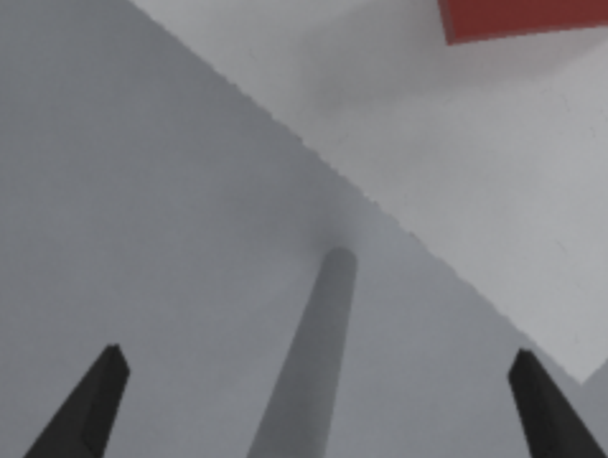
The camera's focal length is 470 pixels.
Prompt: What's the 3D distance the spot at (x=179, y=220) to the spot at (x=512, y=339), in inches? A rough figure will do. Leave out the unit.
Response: 38

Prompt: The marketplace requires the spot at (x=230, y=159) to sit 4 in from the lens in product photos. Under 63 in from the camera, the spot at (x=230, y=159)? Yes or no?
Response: yes

